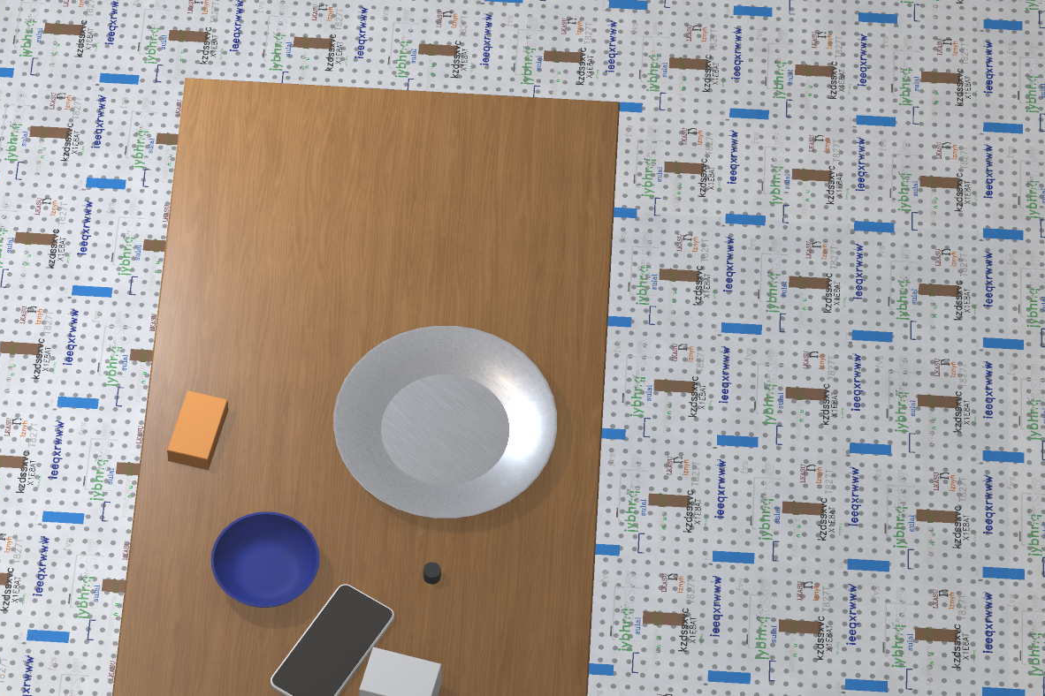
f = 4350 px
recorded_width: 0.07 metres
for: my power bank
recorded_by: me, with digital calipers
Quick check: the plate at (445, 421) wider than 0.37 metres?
no
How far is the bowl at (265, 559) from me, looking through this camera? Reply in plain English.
I'd estimate 4.81 metres.
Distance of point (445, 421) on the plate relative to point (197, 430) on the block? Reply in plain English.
About 0.28 metres apart.
